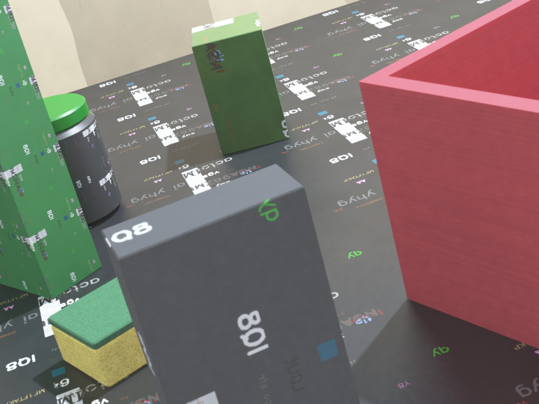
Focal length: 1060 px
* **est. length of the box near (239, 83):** 13.6 centimeters
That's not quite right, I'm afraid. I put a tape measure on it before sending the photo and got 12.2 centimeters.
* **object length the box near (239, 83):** 12.2 centimeters
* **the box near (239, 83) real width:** 6.4 centimeters
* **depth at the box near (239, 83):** 95.9 centimeters
